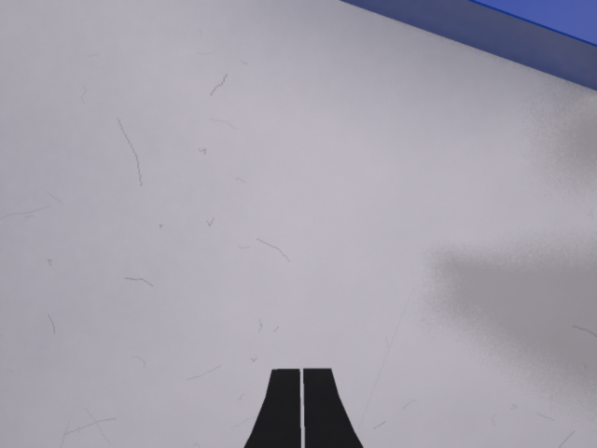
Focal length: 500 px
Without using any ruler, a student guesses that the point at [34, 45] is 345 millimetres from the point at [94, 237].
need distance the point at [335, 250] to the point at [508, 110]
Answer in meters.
0.096
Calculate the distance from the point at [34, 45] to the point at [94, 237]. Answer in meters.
0.085
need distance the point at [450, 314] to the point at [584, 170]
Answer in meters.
0.089
